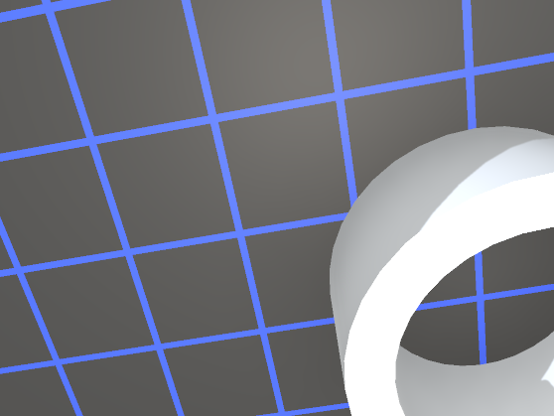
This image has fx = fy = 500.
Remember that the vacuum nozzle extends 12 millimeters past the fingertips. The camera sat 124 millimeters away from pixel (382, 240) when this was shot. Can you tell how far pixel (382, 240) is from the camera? 124 millimeters
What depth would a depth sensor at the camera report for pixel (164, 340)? 180 millimeters
